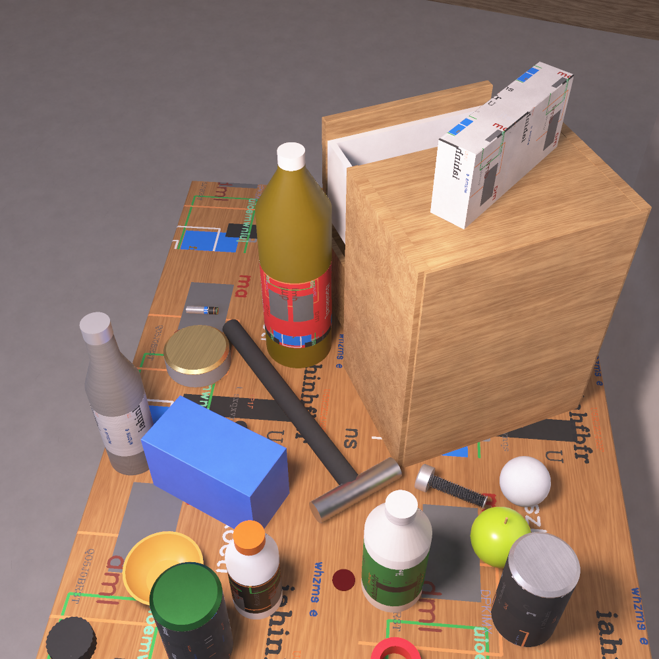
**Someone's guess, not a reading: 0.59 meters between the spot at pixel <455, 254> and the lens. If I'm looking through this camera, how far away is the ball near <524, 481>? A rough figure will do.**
It's 0.91 meters away.

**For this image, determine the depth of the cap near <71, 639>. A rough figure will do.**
About 0.82 meters.

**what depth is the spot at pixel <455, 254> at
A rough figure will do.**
It's 0.77 meters away.

